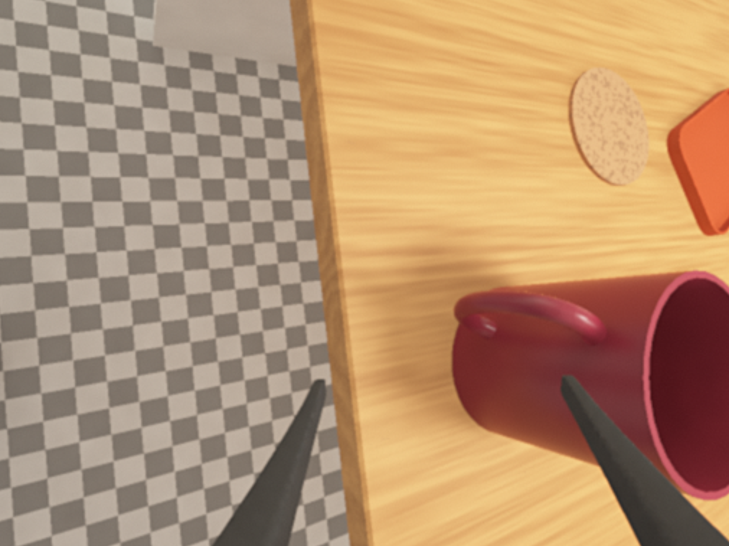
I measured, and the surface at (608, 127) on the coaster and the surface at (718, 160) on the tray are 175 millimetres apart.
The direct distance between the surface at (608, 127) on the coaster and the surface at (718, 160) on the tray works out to 175 millimetres.
